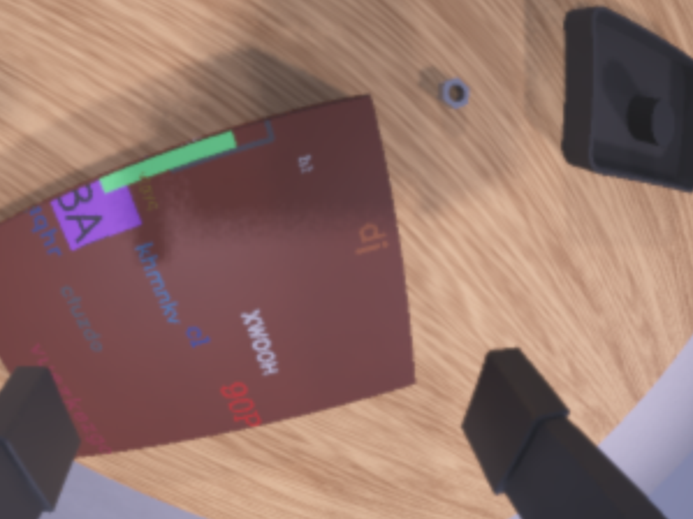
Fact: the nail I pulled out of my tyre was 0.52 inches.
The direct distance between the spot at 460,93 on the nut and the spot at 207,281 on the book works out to 5.5 inches.
